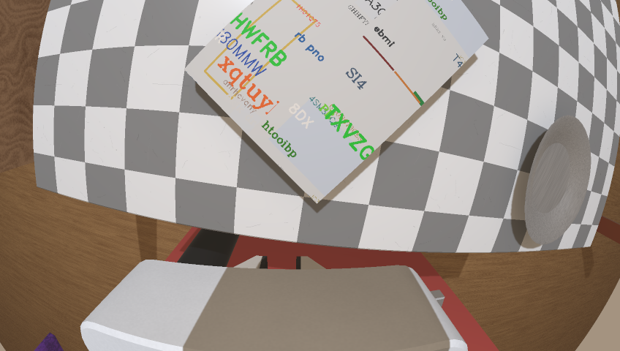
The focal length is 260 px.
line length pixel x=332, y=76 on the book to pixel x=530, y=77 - 225mm.
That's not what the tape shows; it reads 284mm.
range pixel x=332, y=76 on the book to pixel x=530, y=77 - 284mm.
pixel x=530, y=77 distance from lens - 248mm.
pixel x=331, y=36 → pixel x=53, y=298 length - 2801mm.
